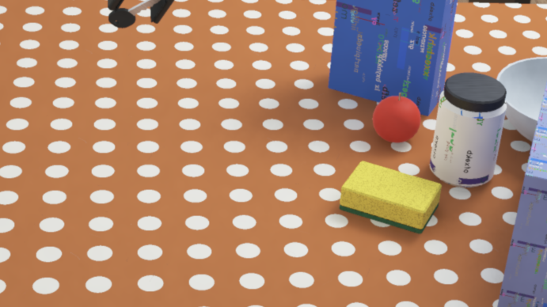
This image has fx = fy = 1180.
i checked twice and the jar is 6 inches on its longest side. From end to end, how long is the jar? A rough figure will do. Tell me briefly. 6 inches end to end.
